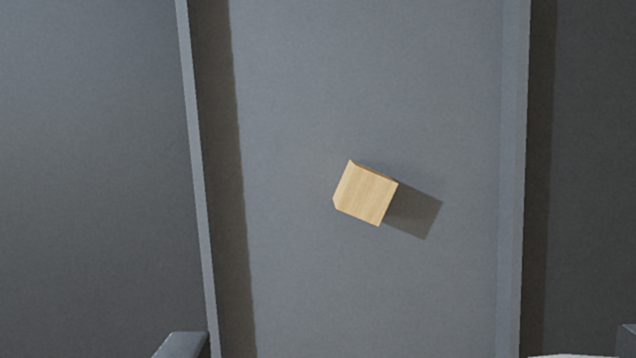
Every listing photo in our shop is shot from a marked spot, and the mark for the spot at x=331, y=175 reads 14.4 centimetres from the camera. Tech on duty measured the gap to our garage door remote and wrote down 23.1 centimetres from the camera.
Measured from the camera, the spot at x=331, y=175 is 14.4 centimetres away.
